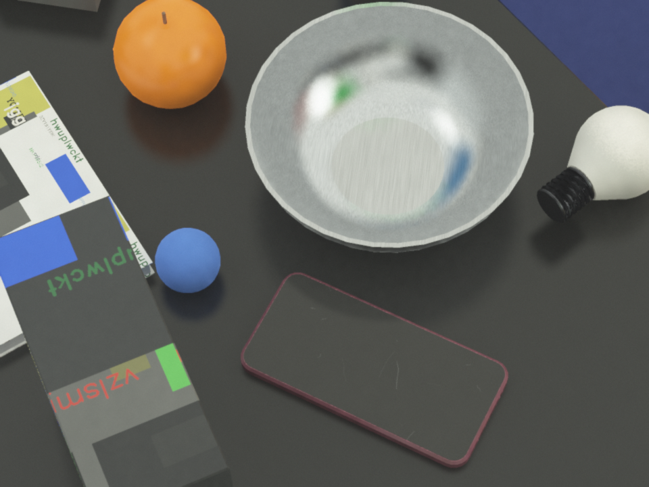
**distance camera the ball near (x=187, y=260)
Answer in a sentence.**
The depth is 105.8 cm.

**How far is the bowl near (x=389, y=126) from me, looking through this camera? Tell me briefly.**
113.9 cm or so.

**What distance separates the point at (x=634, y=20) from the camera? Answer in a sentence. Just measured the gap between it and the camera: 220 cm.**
The camera is 220 cm from the point at (x=634, y=20).

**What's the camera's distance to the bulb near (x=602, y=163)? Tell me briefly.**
Depth: 107.3 cm.

